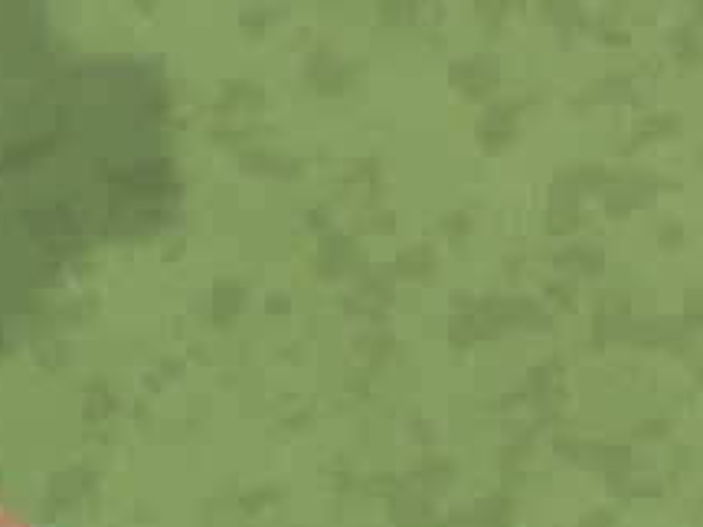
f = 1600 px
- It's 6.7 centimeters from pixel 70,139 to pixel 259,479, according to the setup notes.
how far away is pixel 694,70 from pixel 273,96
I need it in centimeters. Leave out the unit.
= 6.1
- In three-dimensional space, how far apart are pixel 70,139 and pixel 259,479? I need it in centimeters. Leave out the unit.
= 6.7
